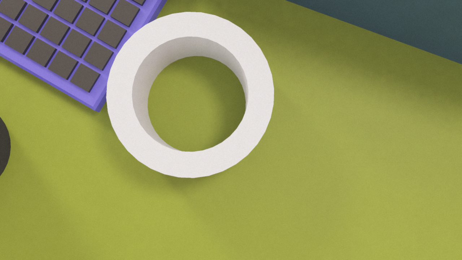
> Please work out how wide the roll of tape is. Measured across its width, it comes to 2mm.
About 109mm, going by the photo. Is 2mm a typo?
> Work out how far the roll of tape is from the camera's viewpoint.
Its depth is about 273mm.
